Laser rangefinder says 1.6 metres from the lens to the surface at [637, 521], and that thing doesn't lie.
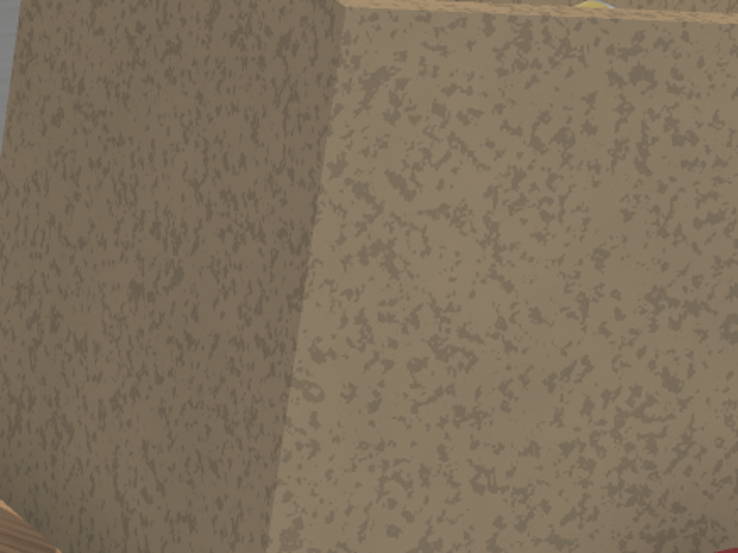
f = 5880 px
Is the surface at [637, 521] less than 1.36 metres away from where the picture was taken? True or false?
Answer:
False.
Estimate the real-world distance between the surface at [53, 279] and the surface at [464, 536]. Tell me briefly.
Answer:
Straight line: 0.17 metres.
